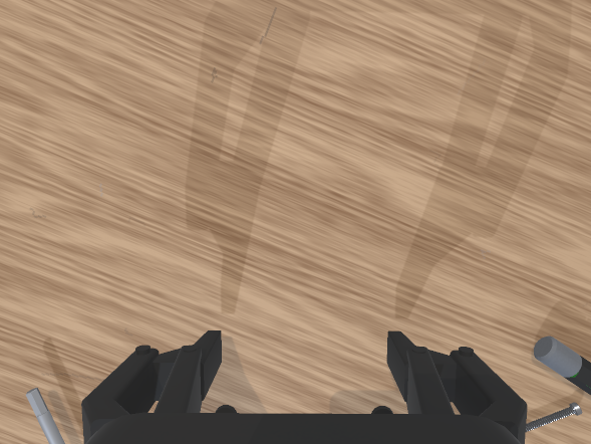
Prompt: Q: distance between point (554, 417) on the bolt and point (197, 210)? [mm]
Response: Close to 165 millimetres.

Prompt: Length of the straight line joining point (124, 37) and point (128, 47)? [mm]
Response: Roughly 4 millimetres in a straight line.

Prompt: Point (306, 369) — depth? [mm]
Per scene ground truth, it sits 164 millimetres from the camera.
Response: I'll go with the given 164 millimetres.

